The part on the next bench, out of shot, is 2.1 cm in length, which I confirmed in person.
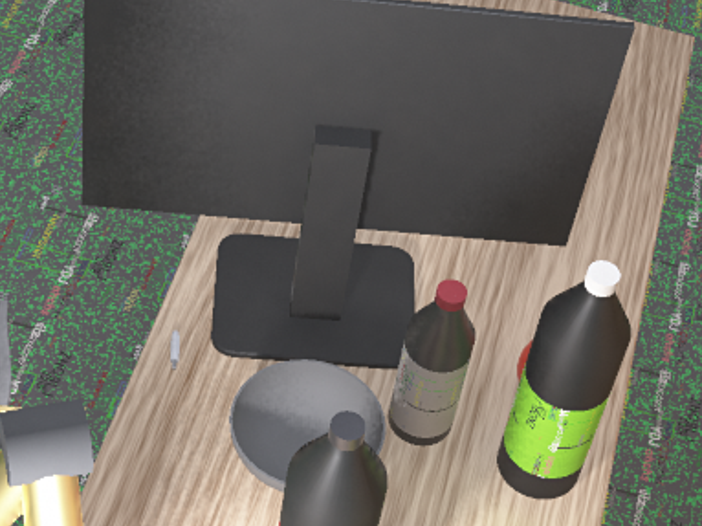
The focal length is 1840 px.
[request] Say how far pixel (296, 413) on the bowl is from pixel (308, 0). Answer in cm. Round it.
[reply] Straight line: 46 cm.
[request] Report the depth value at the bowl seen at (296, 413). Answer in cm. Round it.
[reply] Around 191 cm.
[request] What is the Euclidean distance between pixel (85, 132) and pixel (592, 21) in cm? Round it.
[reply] 51 cm
